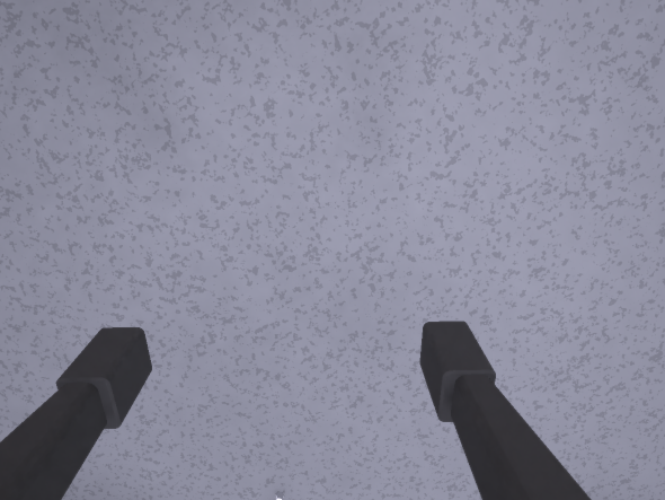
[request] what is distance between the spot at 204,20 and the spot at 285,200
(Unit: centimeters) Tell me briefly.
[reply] As the crow flies, the spot at 204,20 to the spot at 285,200 is 7 centimeters.
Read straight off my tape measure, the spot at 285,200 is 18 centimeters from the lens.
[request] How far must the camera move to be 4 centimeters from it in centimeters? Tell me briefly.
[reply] That would be 14 centimeters.
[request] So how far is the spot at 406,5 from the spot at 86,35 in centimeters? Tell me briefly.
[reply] As the crow flies, the spot at 406,5 to the spot at 86,35 is 12 centimeters.
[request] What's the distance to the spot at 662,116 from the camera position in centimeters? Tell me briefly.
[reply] Relative to the camera, the spot at 662,116 sits at a depth of 17 centimeters.
